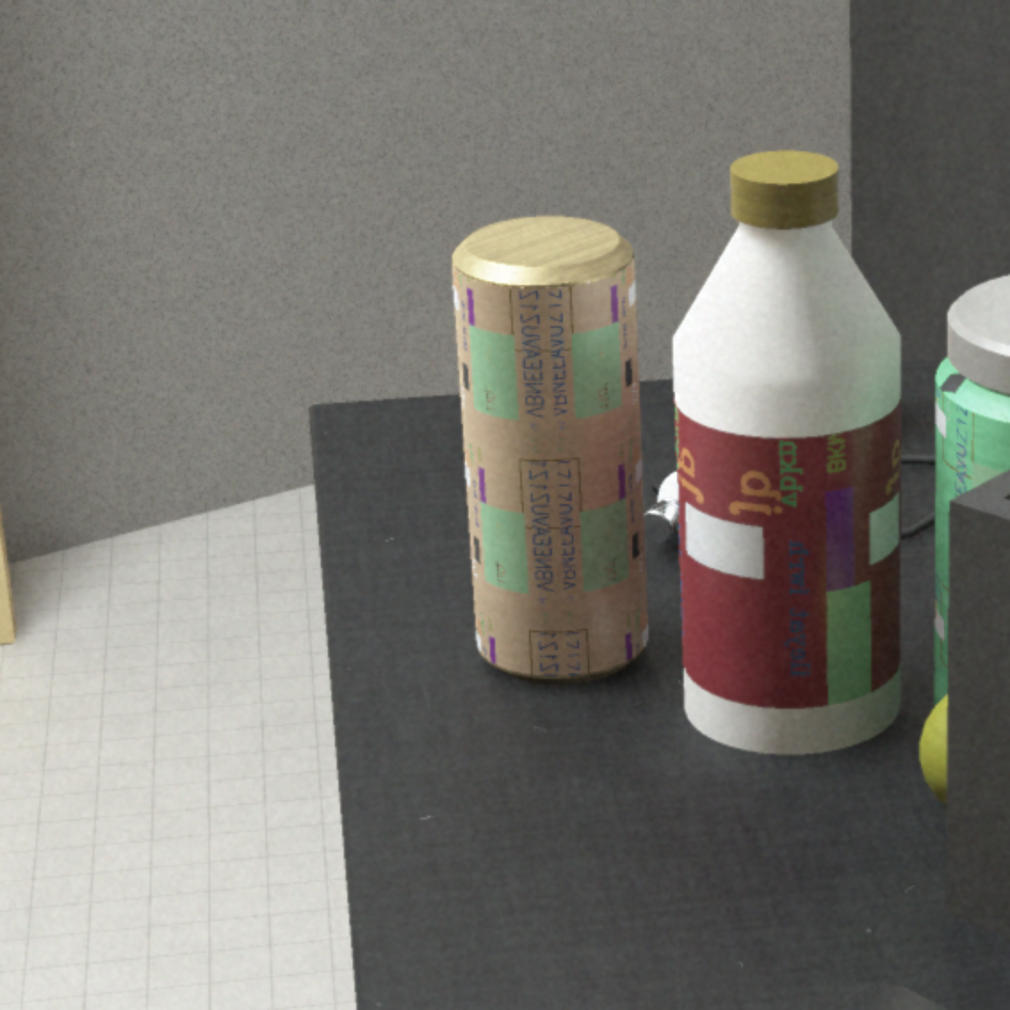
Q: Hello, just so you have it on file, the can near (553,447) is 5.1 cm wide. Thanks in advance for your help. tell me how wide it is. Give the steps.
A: Real size ≈ 5.1 cm (your figure)
No estimate is needed, so the answer is 5.1 cm.
